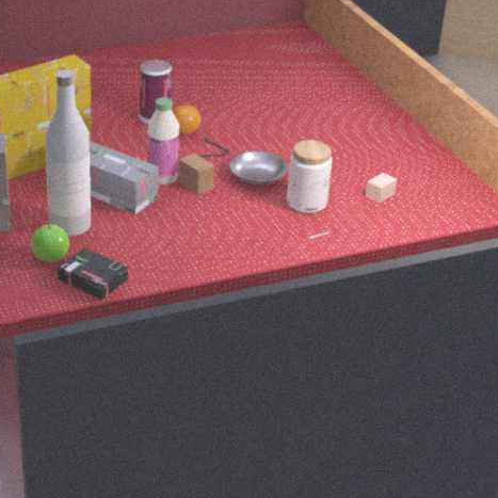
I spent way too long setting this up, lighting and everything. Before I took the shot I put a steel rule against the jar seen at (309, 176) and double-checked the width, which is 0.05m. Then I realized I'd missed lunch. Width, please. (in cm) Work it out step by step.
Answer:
Physical span ≈ 5.0 cm (your figure)
There's nothing to calculate: the width is 5.0 cm.
